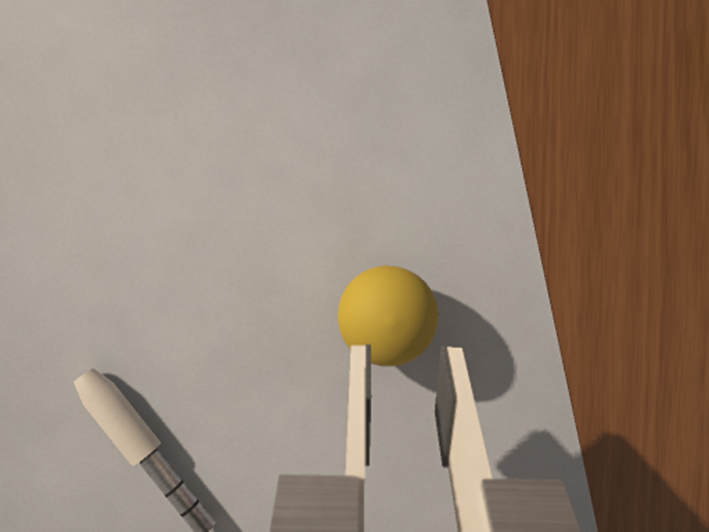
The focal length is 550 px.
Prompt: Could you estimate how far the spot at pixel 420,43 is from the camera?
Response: 0.166 metres

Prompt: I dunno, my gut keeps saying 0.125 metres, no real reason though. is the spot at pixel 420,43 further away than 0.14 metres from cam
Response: yes

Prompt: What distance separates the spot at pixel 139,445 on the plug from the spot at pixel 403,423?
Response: 0.078 metres

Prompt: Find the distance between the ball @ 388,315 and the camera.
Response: 0.142 metres

